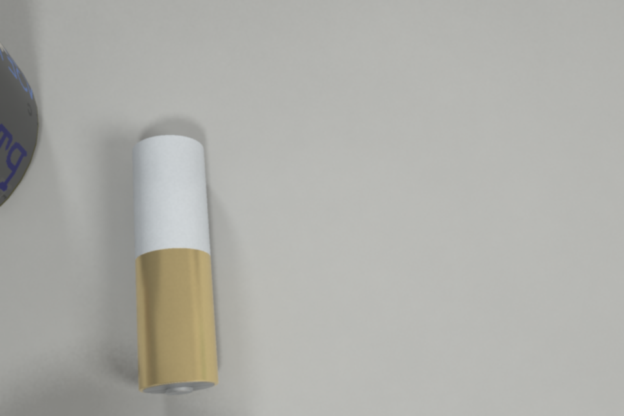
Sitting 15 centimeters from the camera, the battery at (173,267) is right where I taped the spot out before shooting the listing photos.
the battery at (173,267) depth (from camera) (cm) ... 15
